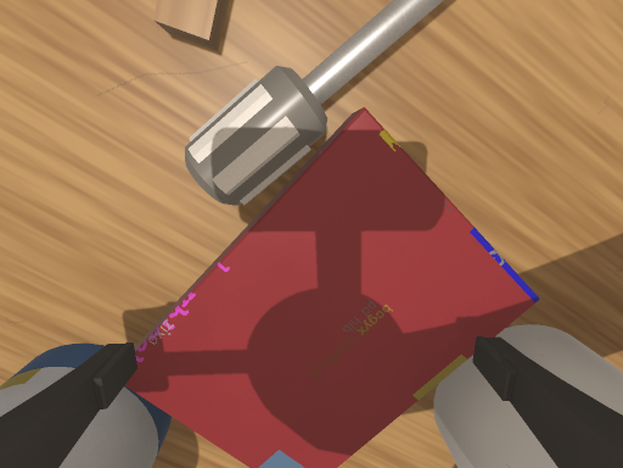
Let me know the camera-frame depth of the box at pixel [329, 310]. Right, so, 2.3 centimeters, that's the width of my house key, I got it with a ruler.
11.1 centimeters.
